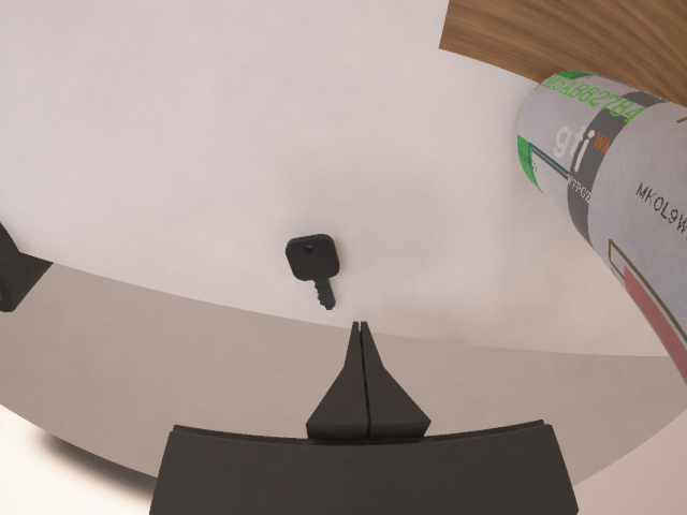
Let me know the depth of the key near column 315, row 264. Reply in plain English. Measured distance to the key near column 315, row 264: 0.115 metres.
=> It's 0.115 metres, as stated.
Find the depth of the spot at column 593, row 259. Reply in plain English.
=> It's 0.114 metres away.
